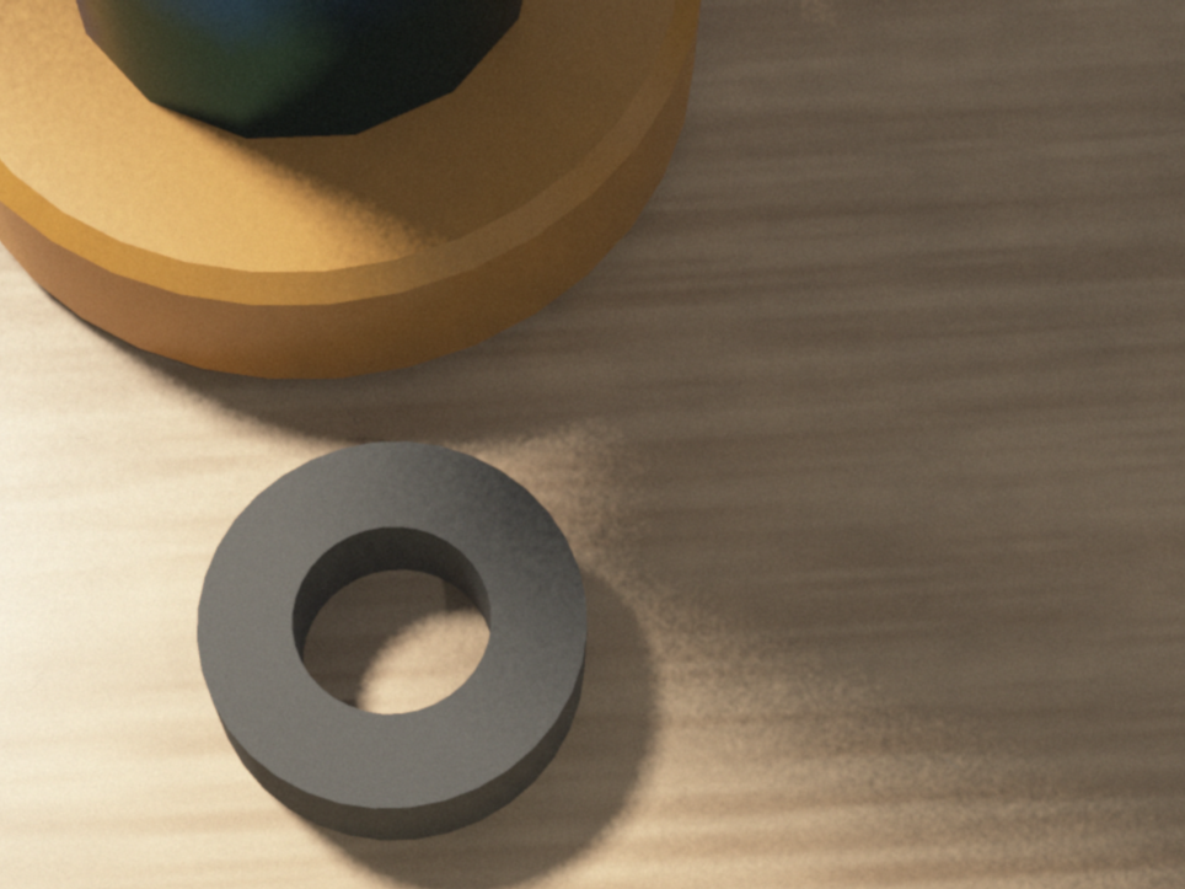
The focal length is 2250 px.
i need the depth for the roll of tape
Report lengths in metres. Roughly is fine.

about 0.37 m

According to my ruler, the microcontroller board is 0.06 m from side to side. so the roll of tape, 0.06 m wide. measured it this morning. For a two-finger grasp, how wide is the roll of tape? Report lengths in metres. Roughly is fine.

0.06 m

